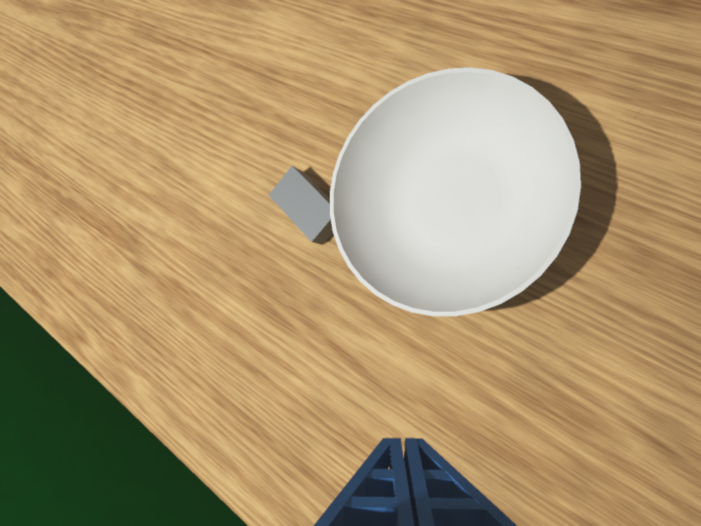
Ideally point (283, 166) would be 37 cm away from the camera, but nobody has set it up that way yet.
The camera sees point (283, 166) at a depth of 43 cm.
